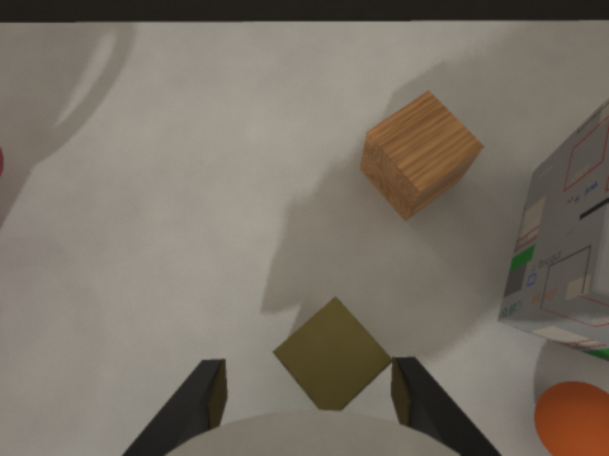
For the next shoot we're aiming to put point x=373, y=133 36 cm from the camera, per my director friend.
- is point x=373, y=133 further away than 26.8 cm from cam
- no
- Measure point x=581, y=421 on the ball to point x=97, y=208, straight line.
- 22.1 cm
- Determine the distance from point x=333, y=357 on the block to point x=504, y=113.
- 15.6 cm
